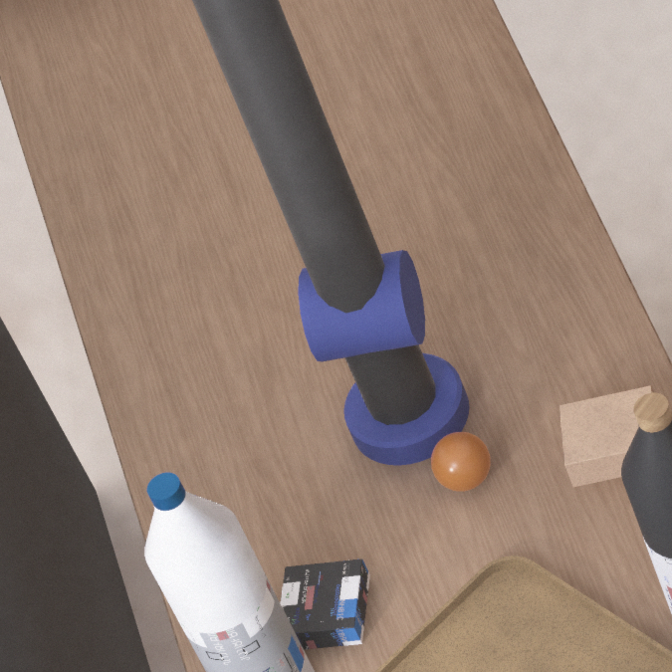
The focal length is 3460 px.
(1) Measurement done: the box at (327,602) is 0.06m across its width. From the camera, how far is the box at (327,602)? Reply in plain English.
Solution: It's 2.47m away.
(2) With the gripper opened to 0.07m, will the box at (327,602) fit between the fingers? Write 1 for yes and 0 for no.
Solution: 1
